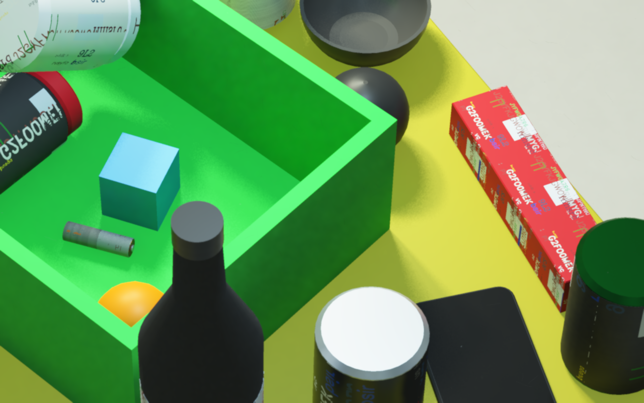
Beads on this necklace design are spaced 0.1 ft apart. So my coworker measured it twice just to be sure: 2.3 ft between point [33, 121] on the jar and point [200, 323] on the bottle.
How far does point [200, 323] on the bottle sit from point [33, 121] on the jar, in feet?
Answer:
2.3
